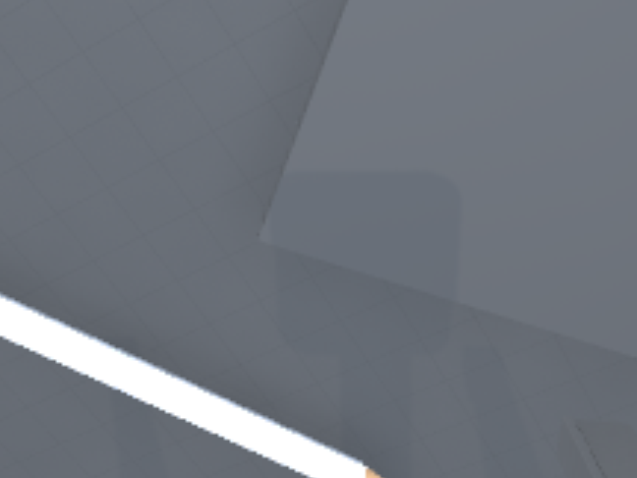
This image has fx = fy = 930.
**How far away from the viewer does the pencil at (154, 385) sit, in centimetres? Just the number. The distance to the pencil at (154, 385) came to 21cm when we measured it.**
21

